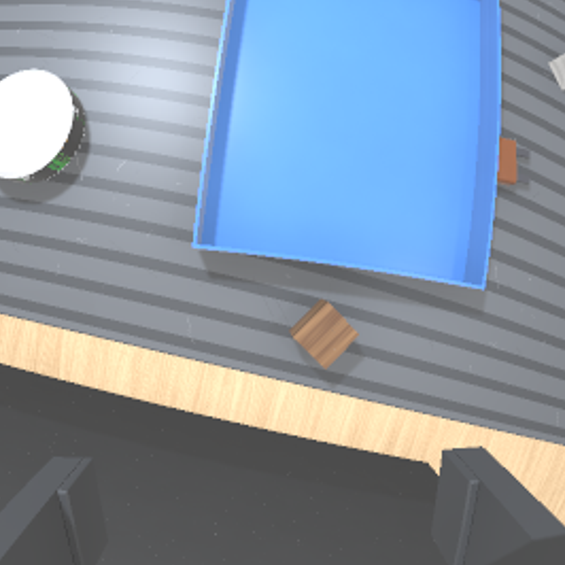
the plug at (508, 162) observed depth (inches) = 13.3
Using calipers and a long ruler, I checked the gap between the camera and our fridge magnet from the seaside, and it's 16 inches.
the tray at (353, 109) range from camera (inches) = 13.3
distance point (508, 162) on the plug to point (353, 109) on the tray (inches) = 5
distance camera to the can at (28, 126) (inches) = 11.4
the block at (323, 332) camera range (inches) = 12.4
